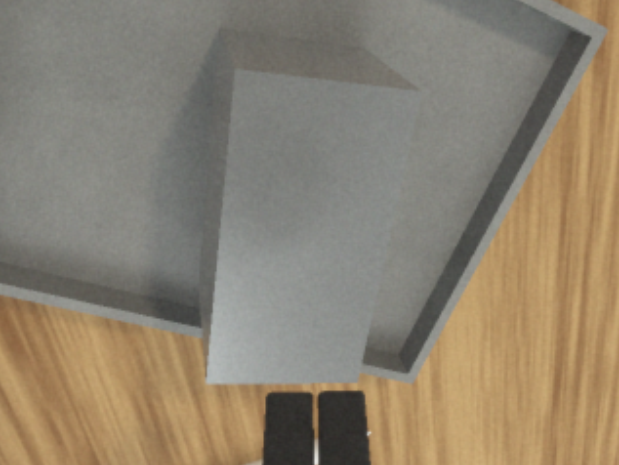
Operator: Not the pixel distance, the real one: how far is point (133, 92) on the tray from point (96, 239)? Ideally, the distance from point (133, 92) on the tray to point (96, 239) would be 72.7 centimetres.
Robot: 4.3 centimetres
